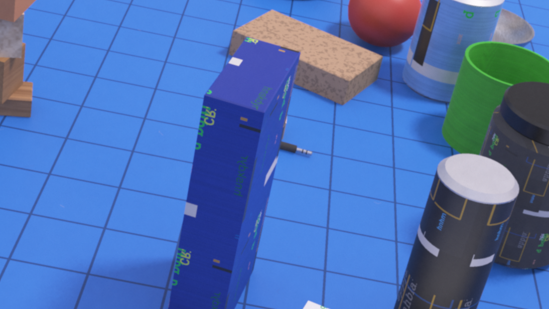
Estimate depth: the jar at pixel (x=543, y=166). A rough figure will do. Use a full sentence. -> Seen from the camera, the jar at pixel (x=543, y=166) lies at a depth of 79 centimetres.
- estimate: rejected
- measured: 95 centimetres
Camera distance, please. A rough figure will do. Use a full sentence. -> The jar at pixel (x=543, y=166) has a depth from the camera of 95 centimetres.
